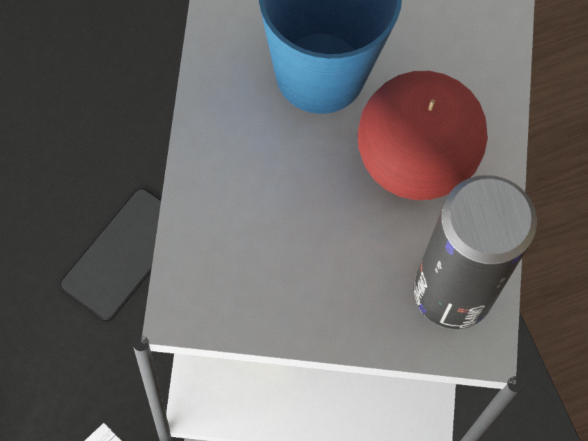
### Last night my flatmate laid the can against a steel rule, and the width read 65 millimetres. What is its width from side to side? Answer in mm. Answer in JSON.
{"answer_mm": 65}

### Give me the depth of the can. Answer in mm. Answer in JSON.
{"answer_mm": 880}

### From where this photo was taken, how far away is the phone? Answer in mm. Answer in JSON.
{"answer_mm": 1764}

